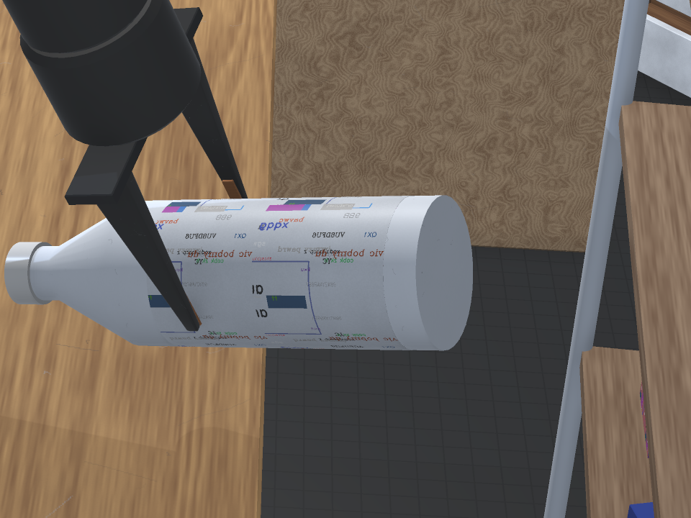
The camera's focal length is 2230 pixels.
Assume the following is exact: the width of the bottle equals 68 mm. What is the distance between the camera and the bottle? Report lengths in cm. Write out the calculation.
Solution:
Physical size ≈ 6.8 cm (as stated)
Edges: (238, 198), (238, 347)
Size in pixels = 347 - 198 = 149 px
Depth = focal length * physical size / size in pixels = 2230 * 6.8 / 149 = 101.8 cm
